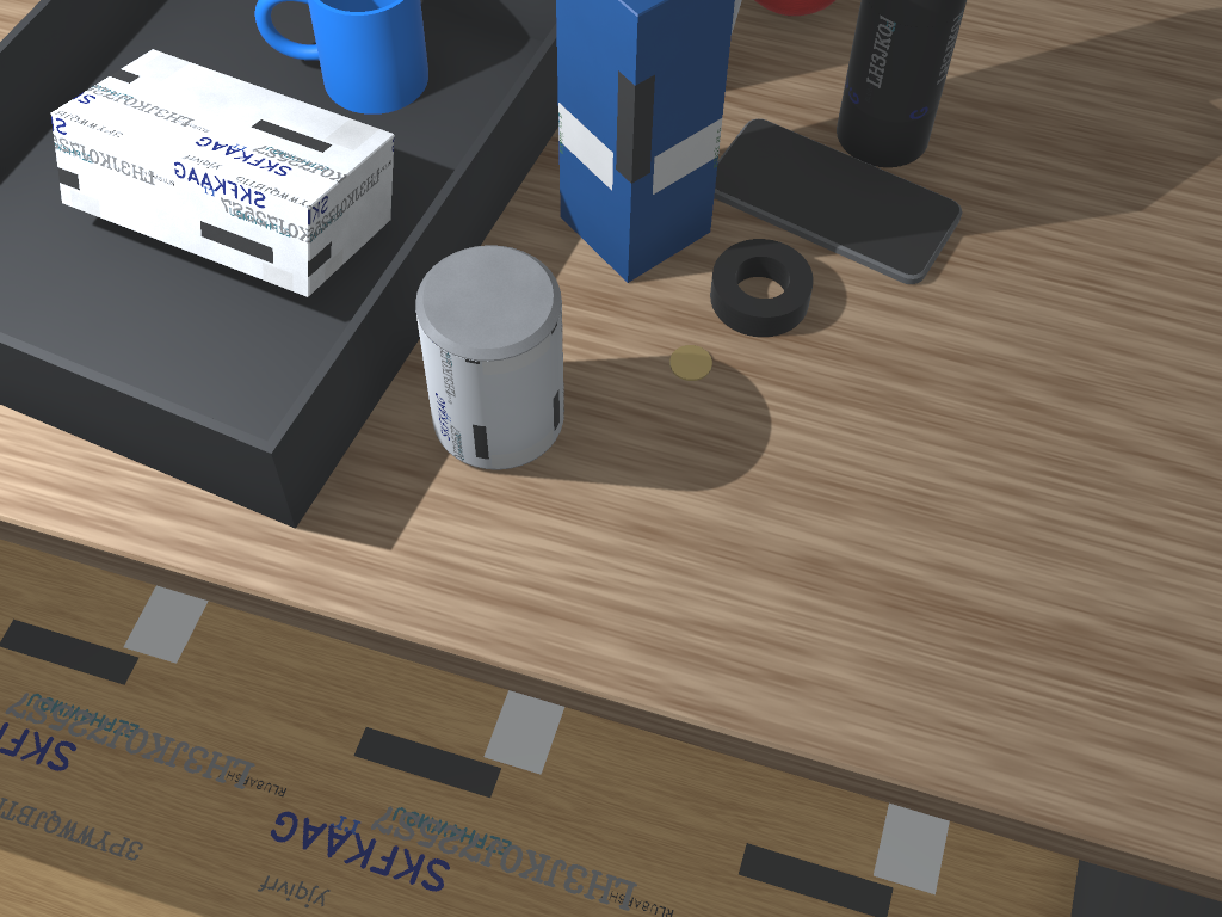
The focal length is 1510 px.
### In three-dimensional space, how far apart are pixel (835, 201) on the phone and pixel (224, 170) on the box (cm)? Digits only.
37

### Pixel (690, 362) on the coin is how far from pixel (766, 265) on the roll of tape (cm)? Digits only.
8

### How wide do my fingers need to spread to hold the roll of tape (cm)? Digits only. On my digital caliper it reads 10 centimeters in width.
10

